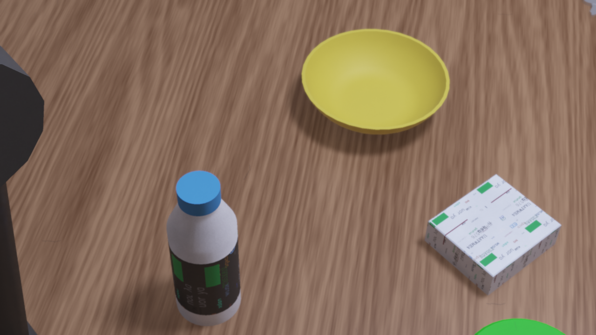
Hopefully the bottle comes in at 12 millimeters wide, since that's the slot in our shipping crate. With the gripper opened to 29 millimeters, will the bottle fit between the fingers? No.
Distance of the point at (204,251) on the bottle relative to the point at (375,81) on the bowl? 318 millimeters.
